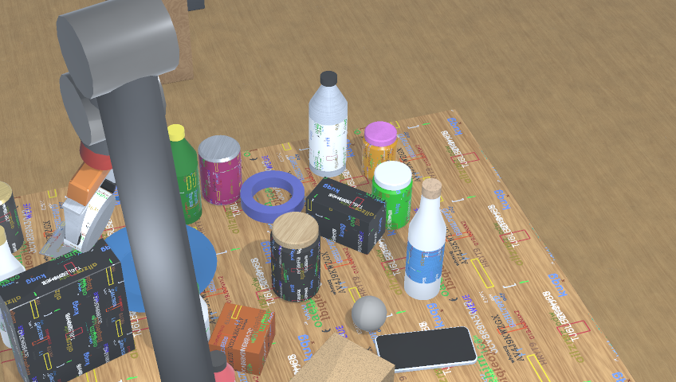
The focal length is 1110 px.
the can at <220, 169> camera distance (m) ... 1.94
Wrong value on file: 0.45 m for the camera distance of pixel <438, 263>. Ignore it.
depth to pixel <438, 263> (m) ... 1.79
